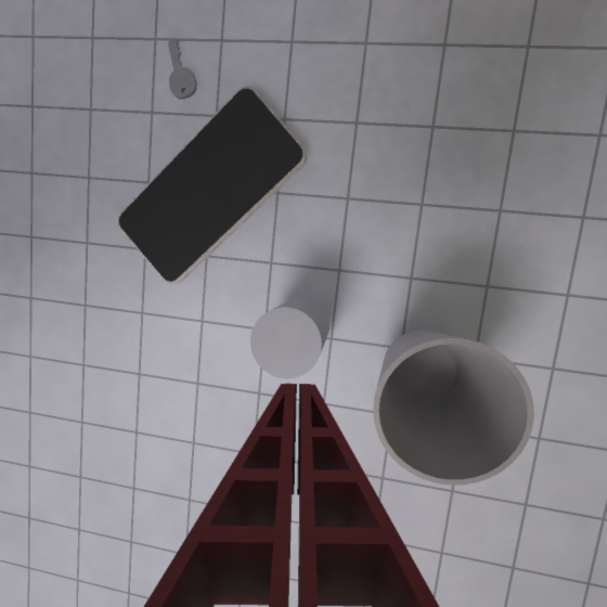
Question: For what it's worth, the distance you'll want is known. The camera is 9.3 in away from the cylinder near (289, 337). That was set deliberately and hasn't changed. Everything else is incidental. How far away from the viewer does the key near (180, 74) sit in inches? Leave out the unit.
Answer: 11.7

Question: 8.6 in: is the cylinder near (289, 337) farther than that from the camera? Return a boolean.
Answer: true

